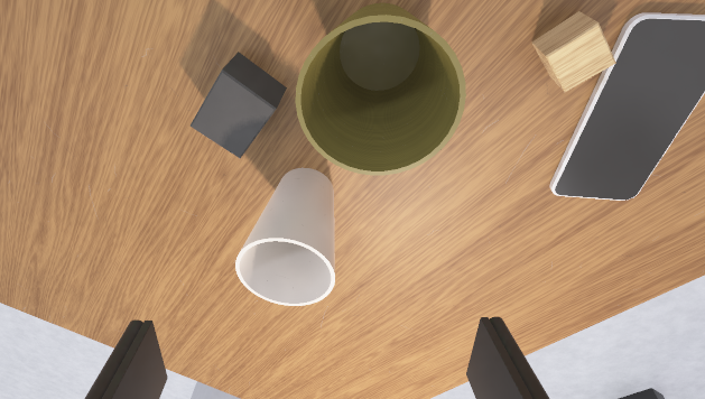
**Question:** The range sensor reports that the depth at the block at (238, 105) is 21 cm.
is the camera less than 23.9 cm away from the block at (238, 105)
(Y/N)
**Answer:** Y.

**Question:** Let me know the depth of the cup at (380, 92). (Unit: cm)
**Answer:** 22.9

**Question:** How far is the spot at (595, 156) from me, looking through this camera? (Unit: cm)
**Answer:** 24.7

